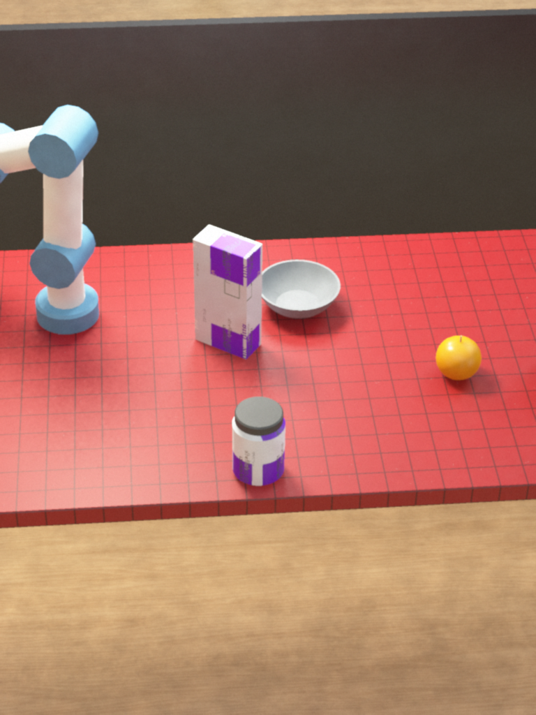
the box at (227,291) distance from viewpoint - 2.21 m.
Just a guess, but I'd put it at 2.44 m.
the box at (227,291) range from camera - 2.21 m.
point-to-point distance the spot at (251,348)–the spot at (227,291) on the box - 0.1 m.
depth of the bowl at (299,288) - 2.39 m.
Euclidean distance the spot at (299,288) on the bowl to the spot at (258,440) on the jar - 0.44 m.
